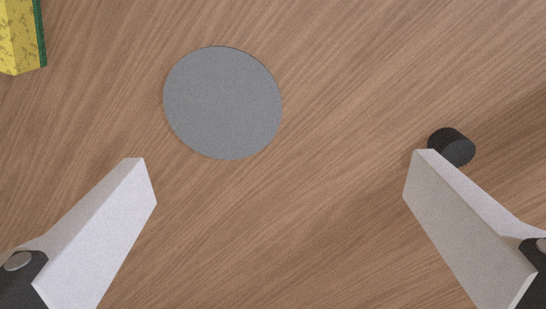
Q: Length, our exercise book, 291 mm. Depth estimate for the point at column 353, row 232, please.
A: About 289 mm.
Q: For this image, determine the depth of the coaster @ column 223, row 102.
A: I'd say 215 mm.
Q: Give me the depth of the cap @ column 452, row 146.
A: 210 mm, roughly.
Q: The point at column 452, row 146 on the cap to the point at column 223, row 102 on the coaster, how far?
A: Straight line: 181 mm.
